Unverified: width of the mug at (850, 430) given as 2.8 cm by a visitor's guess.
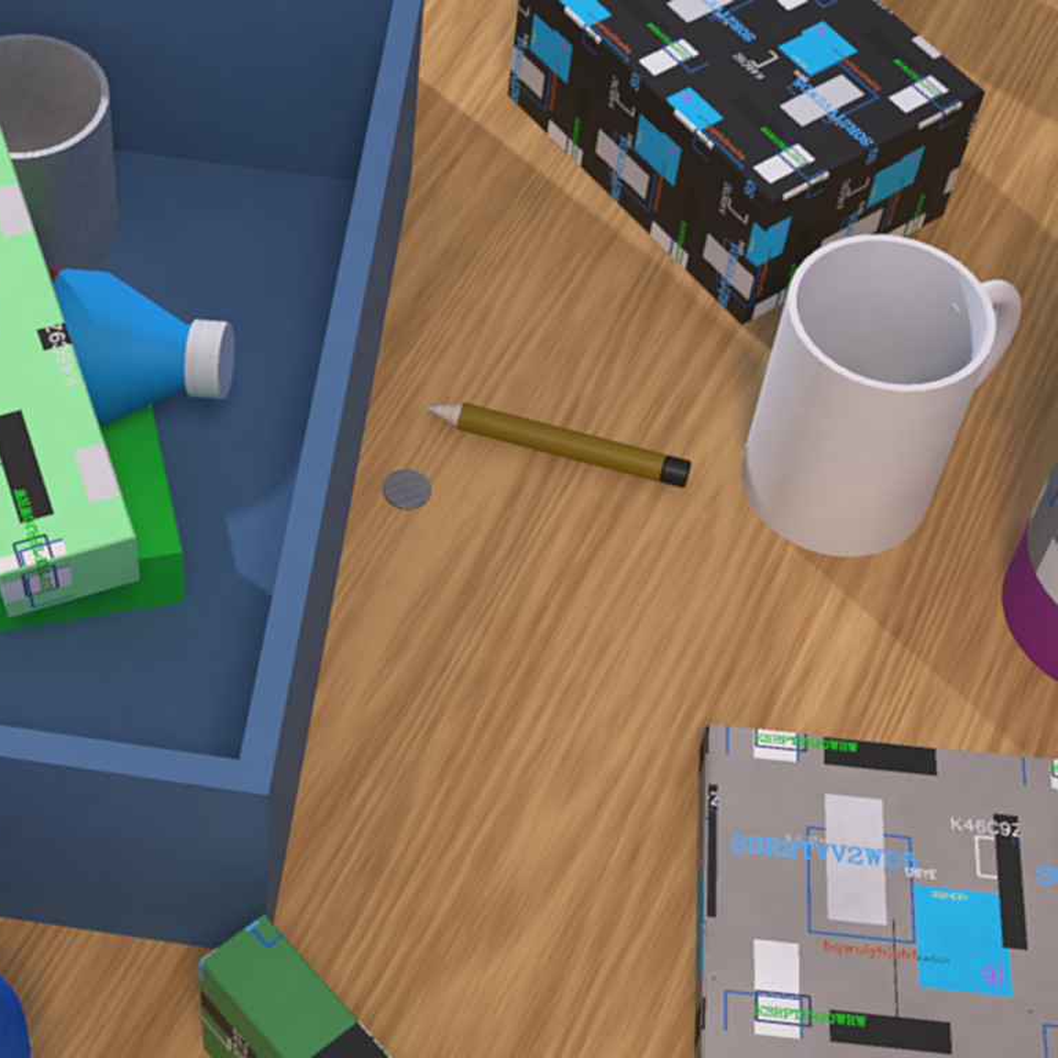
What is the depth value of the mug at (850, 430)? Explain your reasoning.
Real size ≈ 7.9 cm
Opposite edges: (773, 351), (954, 438)
Apparent size = √((954 − 773)² + (438 − 351)²) = 201 px
Focal length ≈ 2320 px
Depth = focal length × real size / apparent size = 2320 × 7.9 / 201 = 91.2 cm
